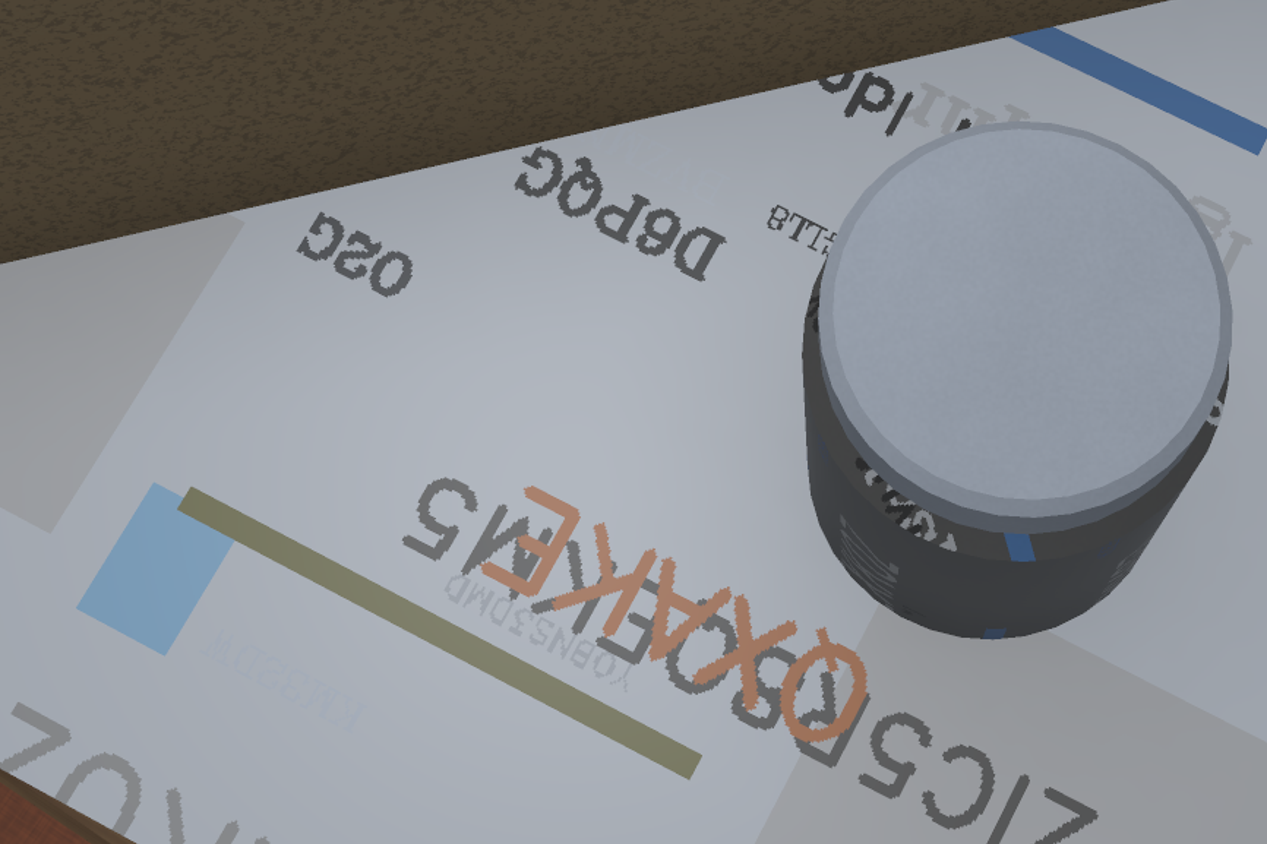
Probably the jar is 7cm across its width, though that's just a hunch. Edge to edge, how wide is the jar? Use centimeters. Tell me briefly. I'd estimate 6cm.
